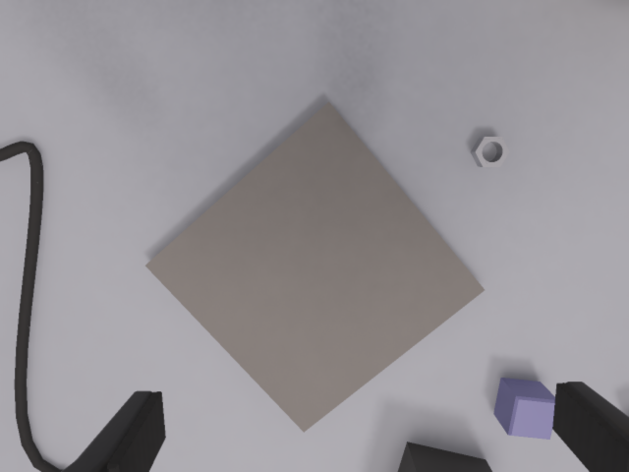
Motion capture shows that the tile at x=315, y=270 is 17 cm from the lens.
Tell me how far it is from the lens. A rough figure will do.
17 cm
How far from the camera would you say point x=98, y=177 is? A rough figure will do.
17 cm
